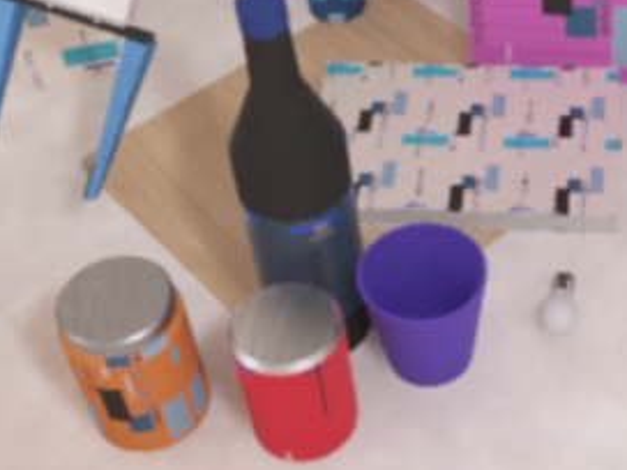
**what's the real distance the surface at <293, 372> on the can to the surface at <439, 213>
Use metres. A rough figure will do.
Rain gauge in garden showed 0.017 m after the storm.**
0.24 m.

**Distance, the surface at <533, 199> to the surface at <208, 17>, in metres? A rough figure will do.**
0.39 m.

